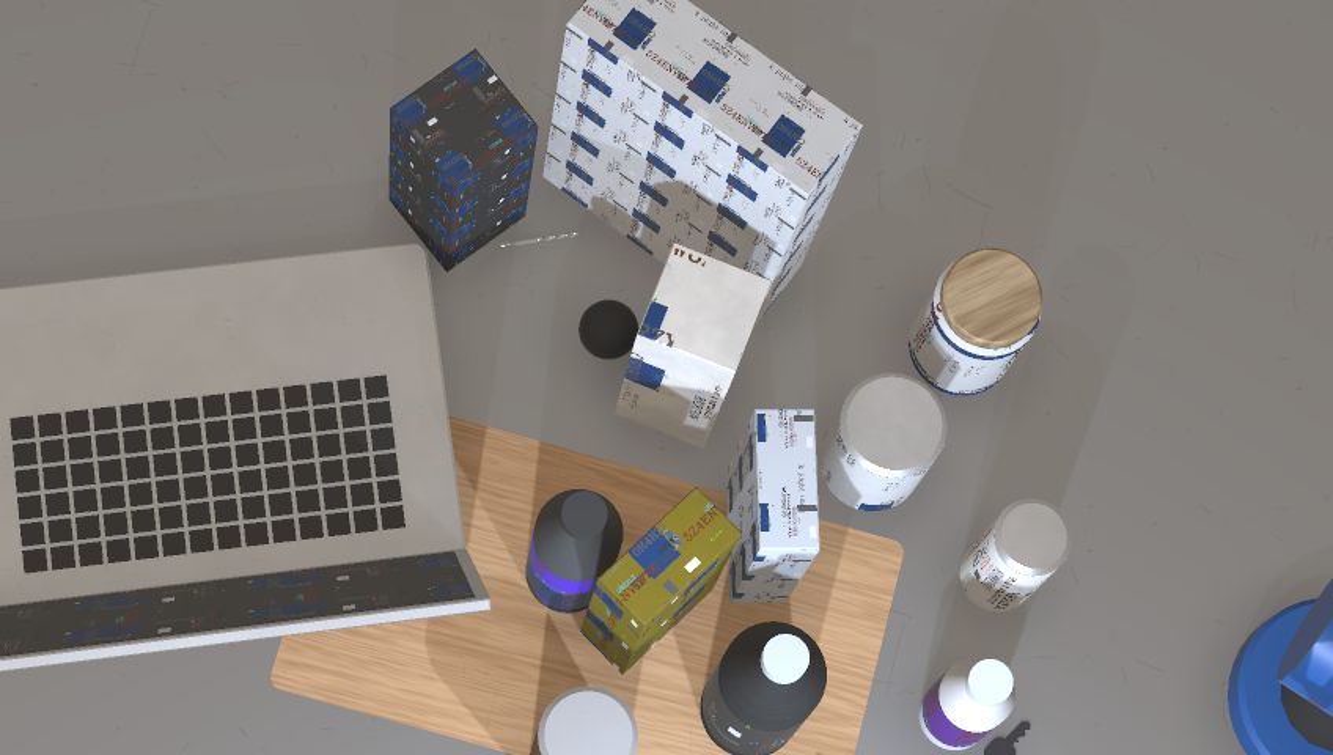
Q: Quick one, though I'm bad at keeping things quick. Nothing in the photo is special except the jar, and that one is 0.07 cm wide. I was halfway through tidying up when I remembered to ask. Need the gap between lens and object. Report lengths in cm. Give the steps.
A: 0.07 cm can't be right, so I'll go by the picture.
True span ≈ 7.2 cm
Edges: (931, 292), (1019, 350)
Span in the image = sqrt((1019 - 931)^2 + (350 - 292)^2) = 105 px
Focal length ≈ 3090 px
Distance from the camera = focal length * true span / span in the image = 3090 * 7.2 / 105 = 211.9 cm
